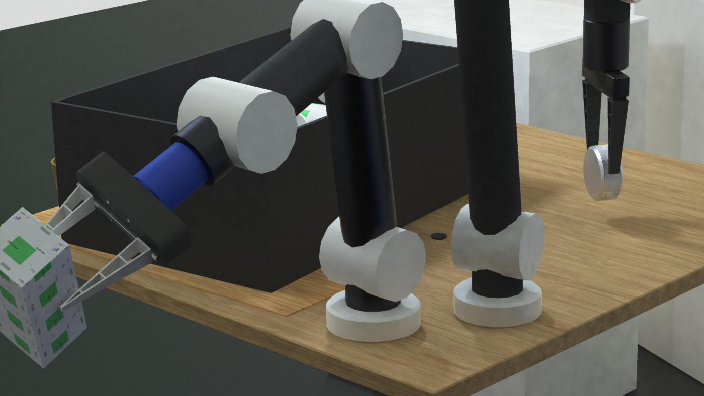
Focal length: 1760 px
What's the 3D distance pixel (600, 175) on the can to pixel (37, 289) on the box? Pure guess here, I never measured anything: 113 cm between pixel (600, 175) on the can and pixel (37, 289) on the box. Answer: About 109 cm
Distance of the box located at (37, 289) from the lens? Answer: About 183 cm
